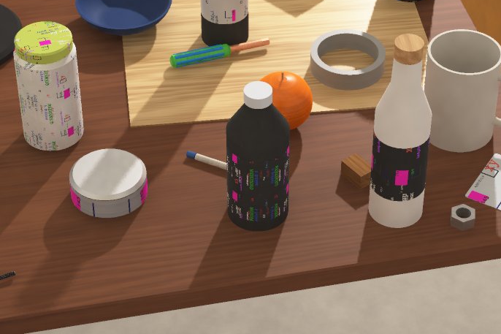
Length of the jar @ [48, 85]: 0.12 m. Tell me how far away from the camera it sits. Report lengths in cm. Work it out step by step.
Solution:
Real size ≈ 12.0 cm (as stated)
Edges: (40, 22), (57, 150)
Size in the image = √((57 − 40)² + (150 − 22)²) = 129 px
Focal length ≈ 1470 px
Depth = focal length × real size / size in the image = 1470 × 12.0 / 129 = 136.7 cm
